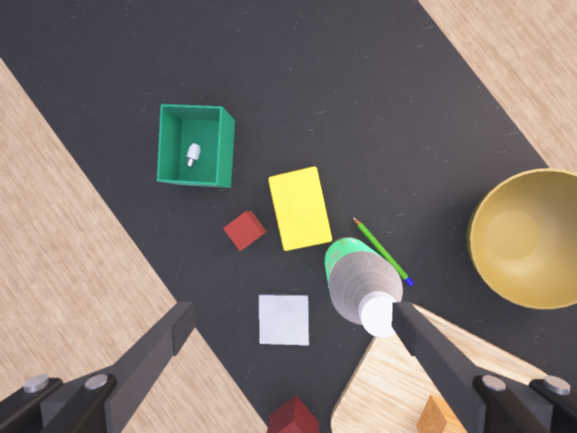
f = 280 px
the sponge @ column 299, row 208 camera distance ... 15.9 in.
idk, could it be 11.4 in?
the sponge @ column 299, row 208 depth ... 15.9 in.
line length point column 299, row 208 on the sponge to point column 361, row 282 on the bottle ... 7.3 in.
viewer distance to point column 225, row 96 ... 17.1 in.
